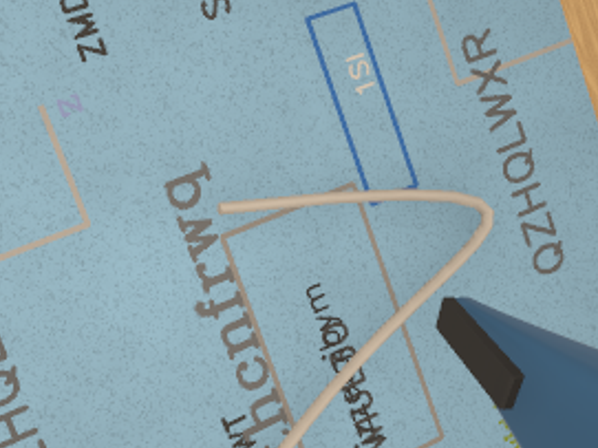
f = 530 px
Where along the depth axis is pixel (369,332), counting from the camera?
23 centimetres
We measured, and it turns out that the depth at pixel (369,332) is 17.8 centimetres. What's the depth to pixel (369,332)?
17.8 centimetres
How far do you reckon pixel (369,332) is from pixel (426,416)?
3.5 centimetres
